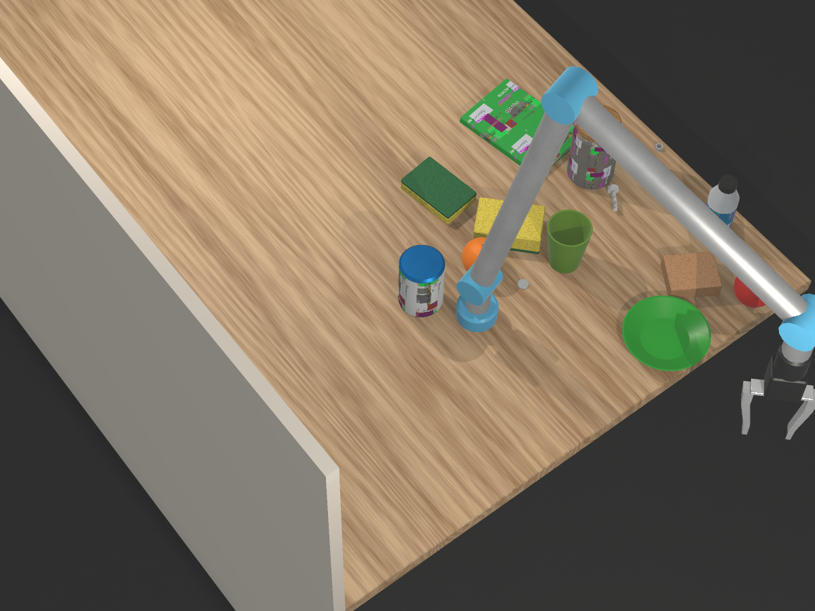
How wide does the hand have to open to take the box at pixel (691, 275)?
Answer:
0.09 meters
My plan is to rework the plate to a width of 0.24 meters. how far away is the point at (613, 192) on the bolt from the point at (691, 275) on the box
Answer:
0.21 meters
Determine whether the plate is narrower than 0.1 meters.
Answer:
no
